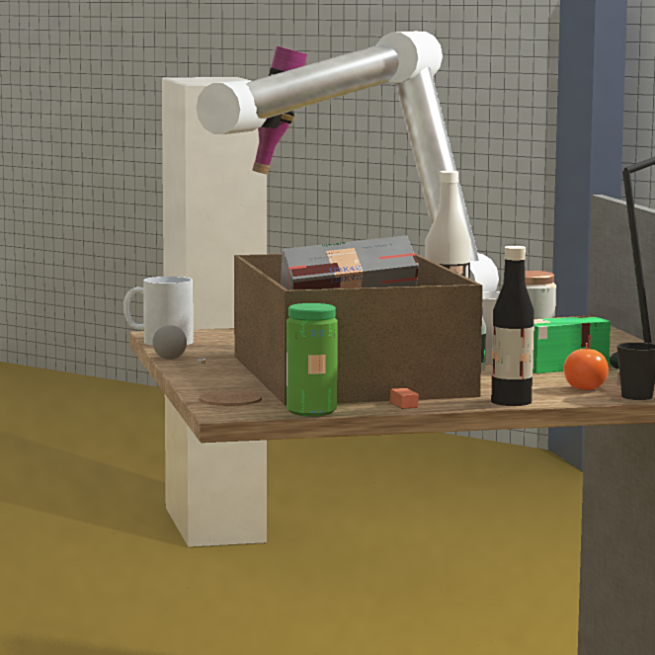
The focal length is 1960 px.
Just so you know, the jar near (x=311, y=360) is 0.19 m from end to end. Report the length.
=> 0.19 m
